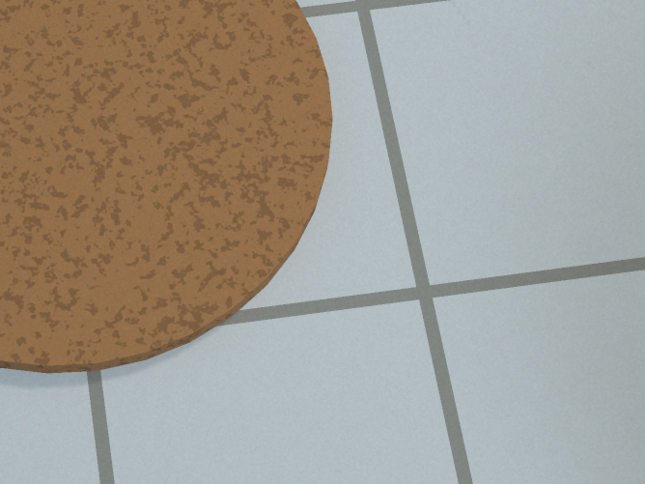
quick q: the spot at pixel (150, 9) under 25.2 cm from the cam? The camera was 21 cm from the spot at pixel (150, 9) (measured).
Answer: yes
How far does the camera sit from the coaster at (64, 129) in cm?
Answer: roughly 20.2 cm
